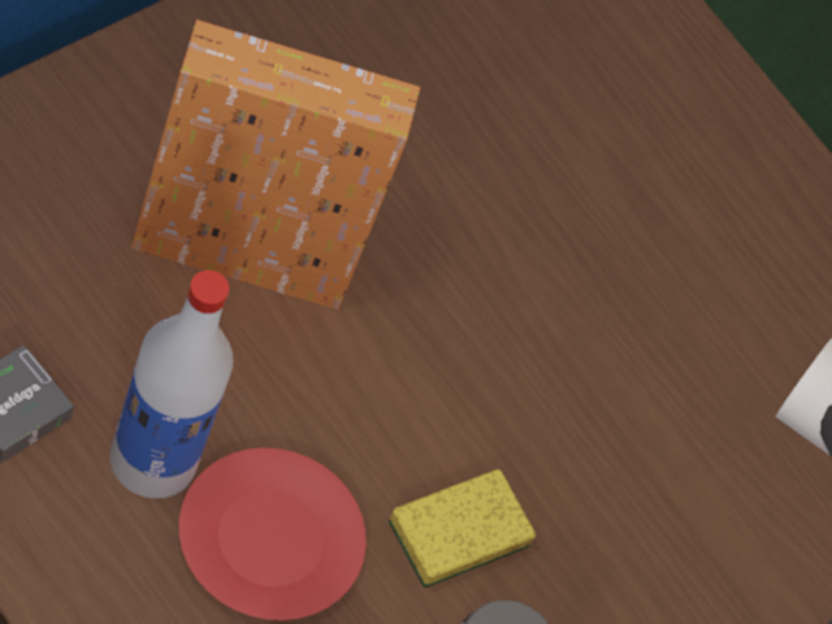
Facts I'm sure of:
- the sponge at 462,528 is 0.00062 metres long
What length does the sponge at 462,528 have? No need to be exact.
It looks closer to 0.1 metres, so I'd double-check that 0.00062 metres.

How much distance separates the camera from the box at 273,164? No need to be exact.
2.8 metres

